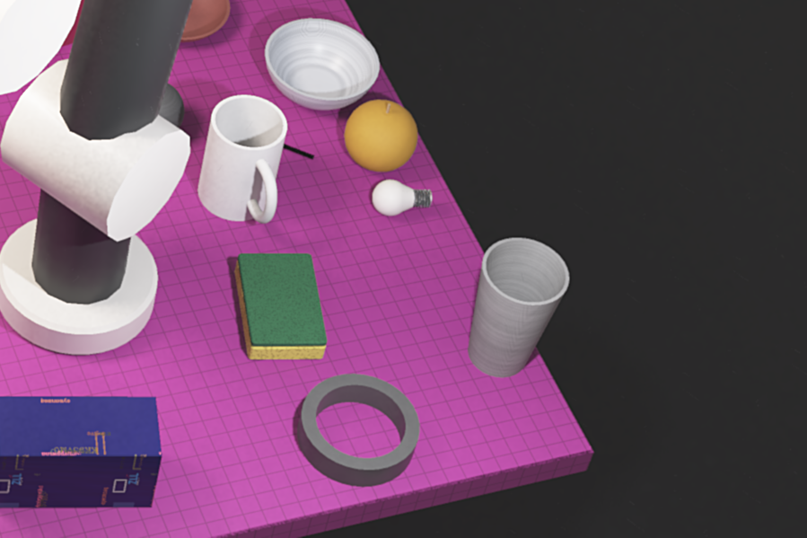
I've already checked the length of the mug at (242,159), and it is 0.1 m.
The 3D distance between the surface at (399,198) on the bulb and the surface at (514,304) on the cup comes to 0.2 m.
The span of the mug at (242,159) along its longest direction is 0.1 m.
